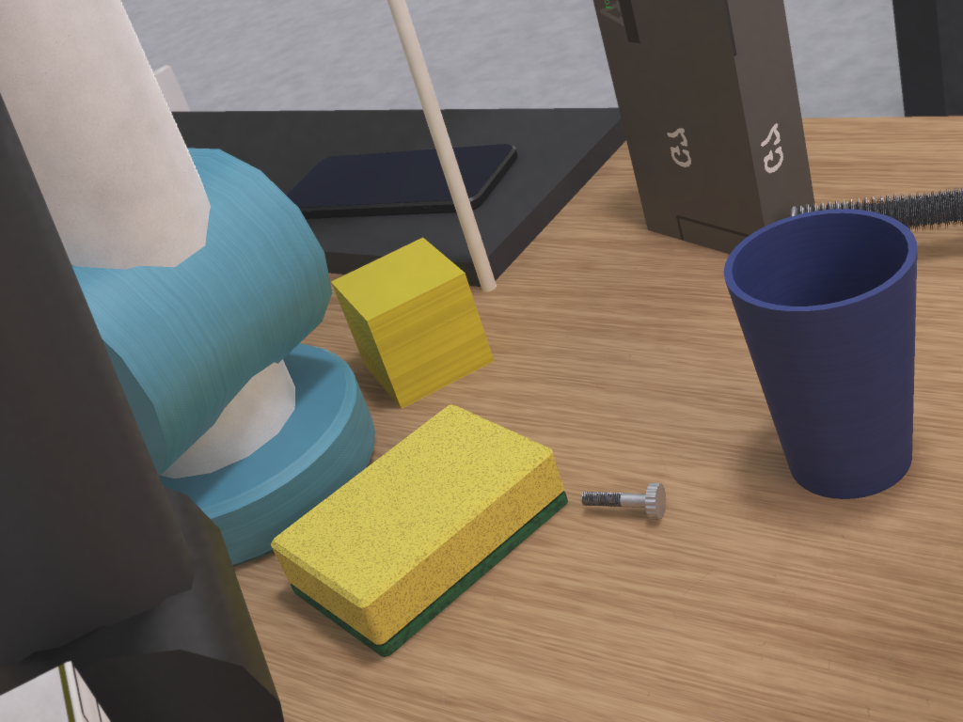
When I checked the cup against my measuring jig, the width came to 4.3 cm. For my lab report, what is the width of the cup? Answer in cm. 4.3 cm.
